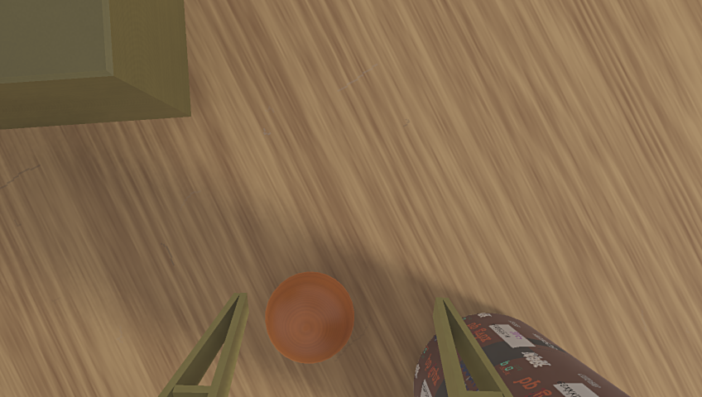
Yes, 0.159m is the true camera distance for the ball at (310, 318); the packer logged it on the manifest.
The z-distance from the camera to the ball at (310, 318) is 0.159m.
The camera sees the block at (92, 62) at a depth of 0.128m.
